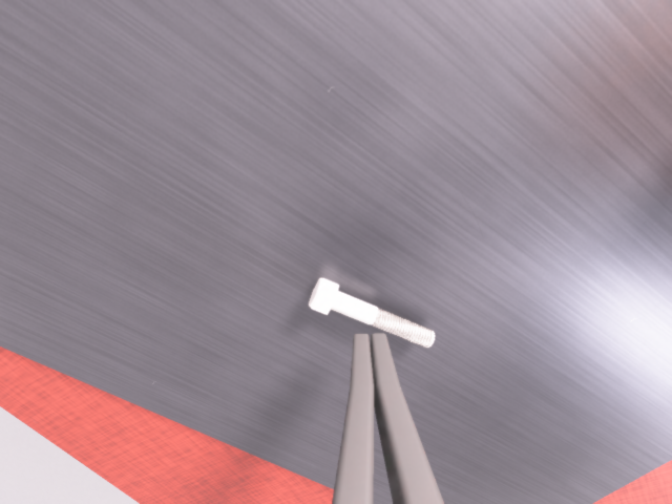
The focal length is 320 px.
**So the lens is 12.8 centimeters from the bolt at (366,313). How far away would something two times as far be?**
25.6 centimeters

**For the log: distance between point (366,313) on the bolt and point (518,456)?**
Approximately 13.6 centimeters

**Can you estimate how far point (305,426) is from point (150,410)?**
Approximately 8.2 centimeters

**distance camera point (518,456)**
Approximately 17.7 centimeters

